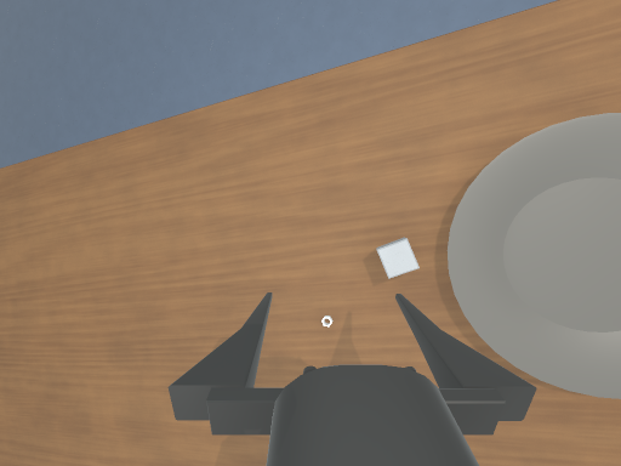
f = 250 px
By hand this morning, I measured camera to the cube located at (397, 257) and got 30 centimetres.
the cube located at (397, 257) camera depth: 30 centimetres
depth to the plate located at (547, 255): 28.9 centimetres
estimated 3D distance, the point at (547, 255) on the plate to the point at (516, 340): 10.3 centimetres
